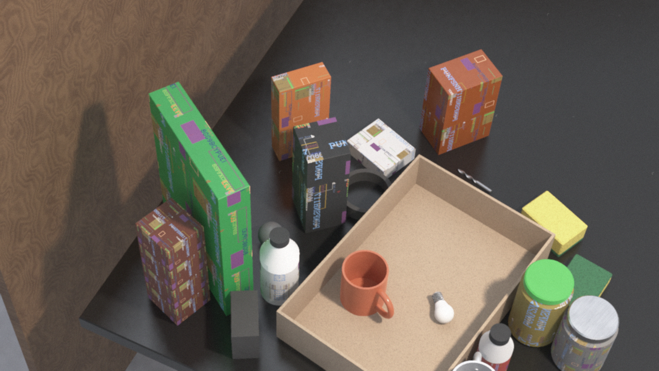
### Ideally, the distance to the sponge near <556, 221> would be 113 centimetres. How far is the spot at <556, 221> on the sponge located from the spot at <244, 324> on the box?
Approximately 54 centimetres.

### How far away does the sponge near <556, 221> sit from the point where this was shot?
Approximately 184 centimetres.

